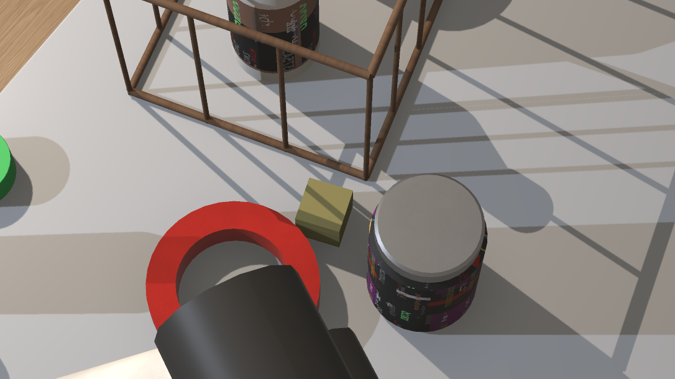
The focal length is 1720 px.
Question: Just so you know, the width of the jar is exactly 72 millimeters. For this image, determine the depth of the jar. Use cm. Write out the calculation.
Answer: Actual size ≈ 7.2 cm (from the question)
Endpoints: (368, 248), (483, 256)
Size in the image = √((483 - 368)² + (256 - 248)²) = 115 px
Distance from the camera = focal length · actual size / size in the image = 1720 · 7.2 / 115 = 107.7 cm
